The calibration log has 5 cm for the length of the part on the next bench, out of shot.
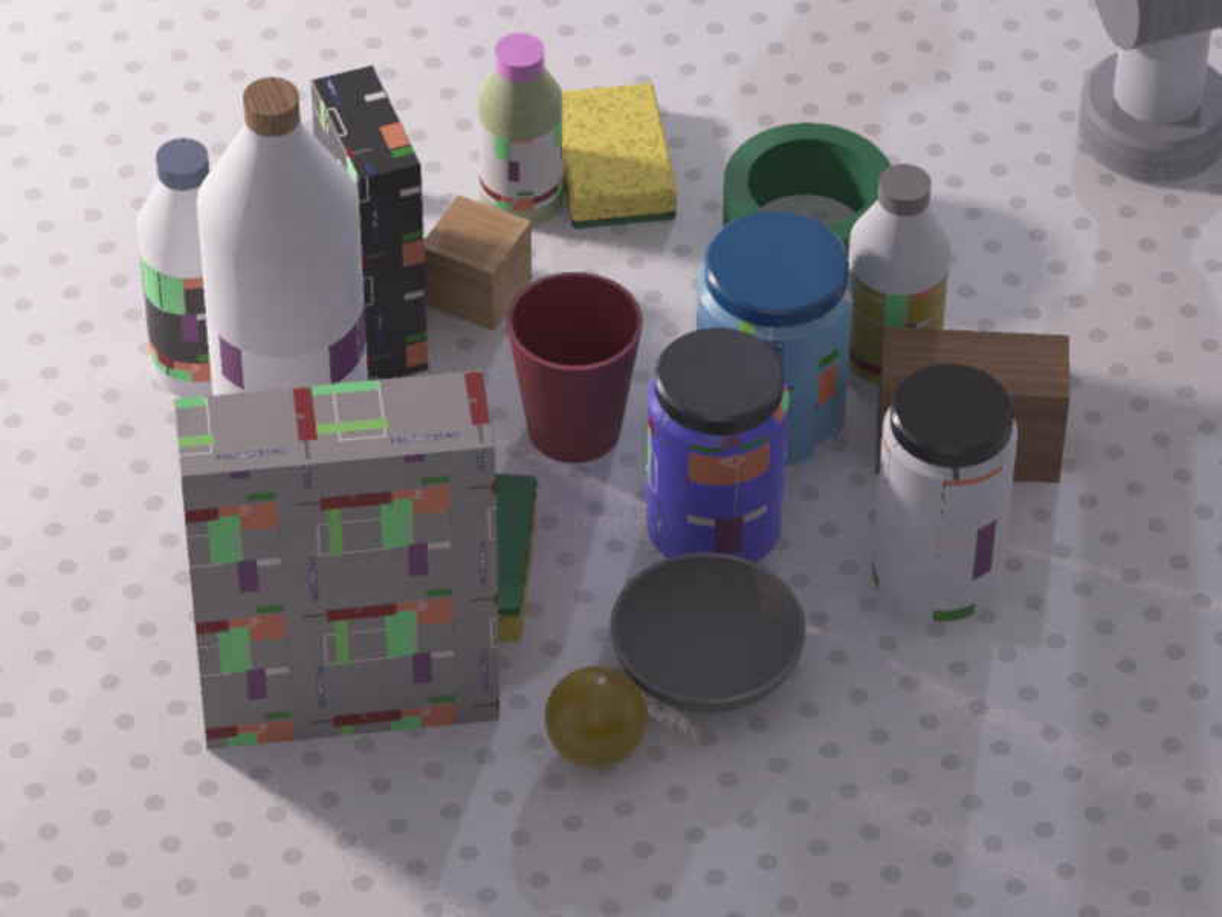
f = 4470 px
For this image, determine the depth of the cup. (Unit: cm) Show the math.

Actual size ≈ 11.1 cm
Opposite edges: (575, 272), (575, 462)
Apparent size = 462 − 272 = 190 px
Distance = focal length × actual size ÷ apparent size = 4470 × 11.1 ÷ 190 = 261.1 cm
